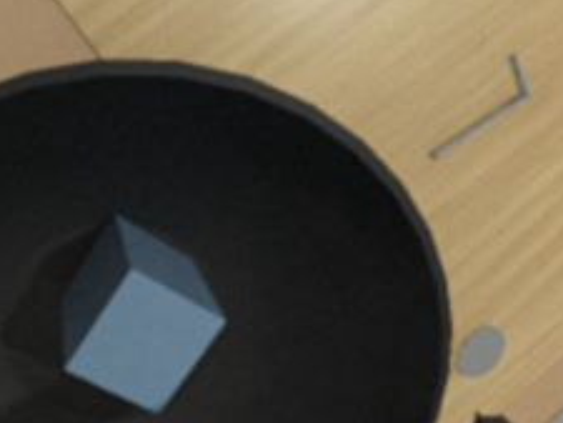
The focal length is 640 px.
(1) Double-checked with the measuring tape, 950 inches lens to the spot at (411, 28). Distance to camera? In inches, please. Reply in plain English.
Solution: About 7.6 inches, going by the photo. Is 950 inches a typo?
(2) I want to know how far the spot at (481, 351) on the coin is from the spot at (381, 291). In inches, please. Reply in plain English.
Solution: ~3.6 inches
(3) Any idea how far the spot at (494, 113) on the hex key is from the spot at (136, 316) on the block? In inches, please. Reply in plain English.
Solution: 5.4 inches
